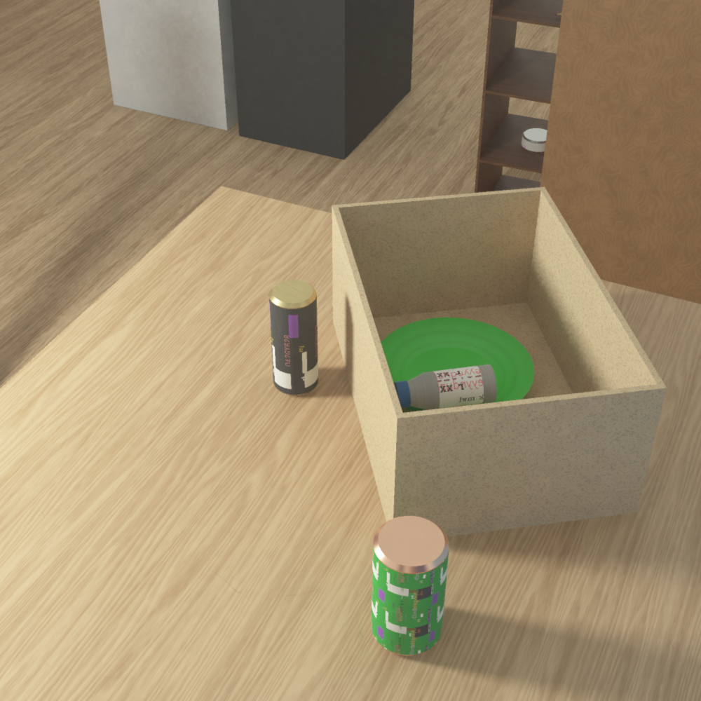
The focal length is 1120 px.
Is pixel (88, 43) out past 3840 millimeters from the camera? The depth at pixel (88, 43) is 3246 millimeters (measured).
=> No
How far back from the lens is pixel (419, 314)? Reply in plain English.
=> It's 1108 millimeters away.
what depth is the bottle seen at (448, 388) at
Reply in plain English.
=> The camera is 960 millimeters from the bottle seen at (448, 388).
